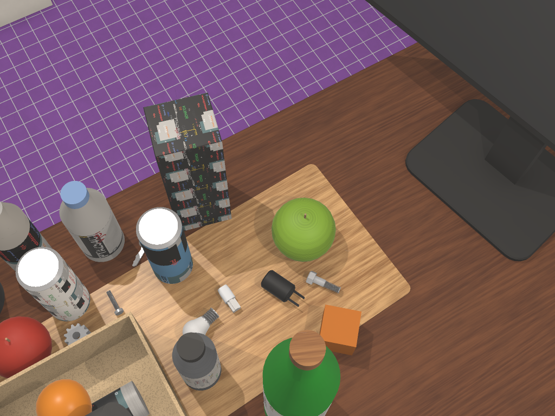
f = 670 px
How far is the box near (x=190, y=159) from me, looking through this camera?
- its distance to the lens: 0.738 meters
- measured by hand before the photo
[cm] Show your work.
Distance from the camera = 73.8 cm, as given
So the depth is 73.8 cm.
